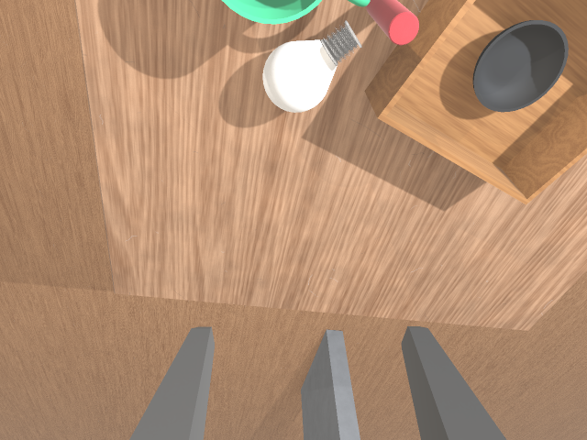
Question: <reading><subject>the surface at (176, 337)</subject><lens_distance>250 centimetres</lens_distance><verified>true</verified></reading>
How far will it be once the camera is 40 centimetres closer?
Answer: 210 centimetres.

